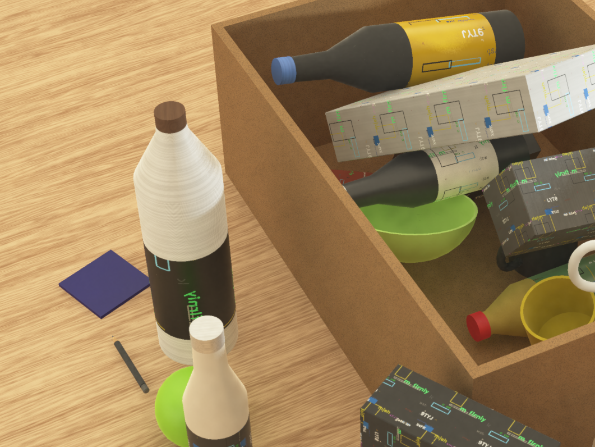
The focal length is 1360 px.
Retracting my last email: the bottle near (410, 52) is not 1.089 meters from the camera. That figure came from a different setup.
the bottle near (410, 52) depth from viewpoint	1.525 meters
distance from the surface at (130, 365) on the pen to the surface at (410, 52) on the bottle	0.466 meters
